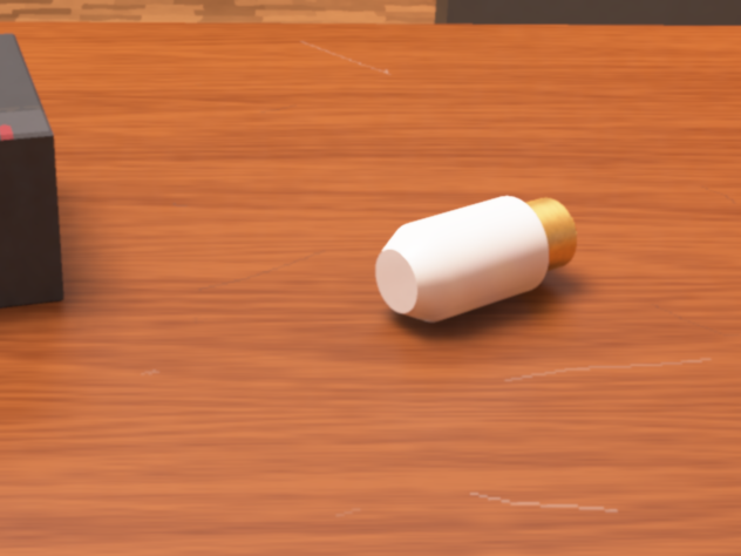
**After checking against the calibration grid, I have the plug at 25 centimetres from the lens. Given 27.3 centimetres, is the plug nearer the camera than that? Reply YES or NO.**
YES

